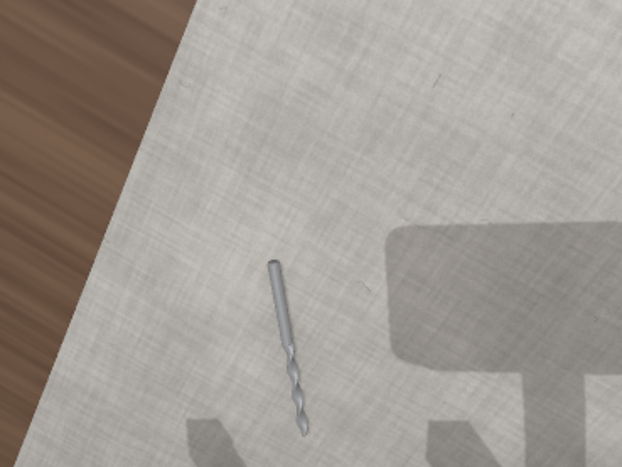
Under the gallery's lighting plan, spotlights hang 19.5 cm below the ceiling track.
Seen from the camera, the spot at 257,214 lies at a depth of 18.3 cm.
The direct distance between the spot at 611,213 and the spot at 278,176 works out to 8.9 cm.
